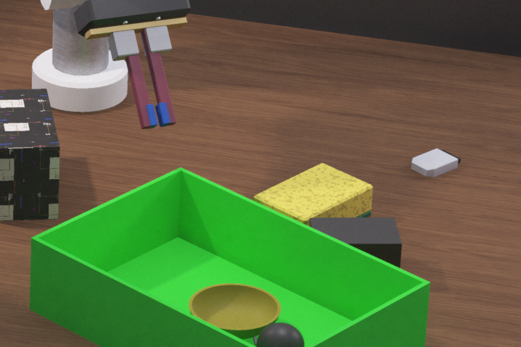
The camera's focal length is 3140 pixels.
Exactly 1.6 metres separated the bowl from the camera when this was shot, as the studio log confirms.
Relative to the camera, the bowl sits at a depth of 1.6 metres.
